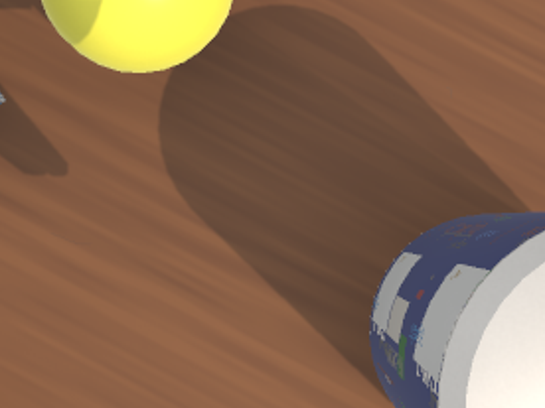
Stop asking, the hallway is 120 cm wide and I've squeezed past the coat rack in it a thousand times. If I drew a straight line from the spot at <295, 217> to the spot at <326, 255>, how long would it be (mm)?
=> 16
